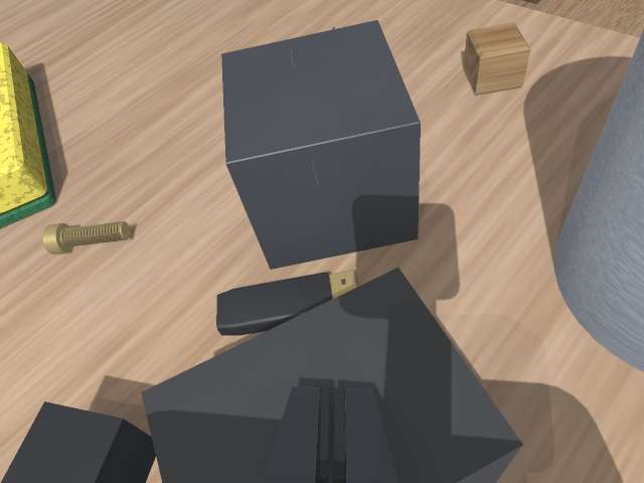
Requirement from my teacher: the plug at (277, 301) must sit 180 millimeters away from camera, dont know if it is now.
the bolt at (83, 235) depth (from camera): 199 millimeters
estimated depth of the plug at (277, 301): 168 millimeters
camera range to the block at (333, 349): 118 millimeters
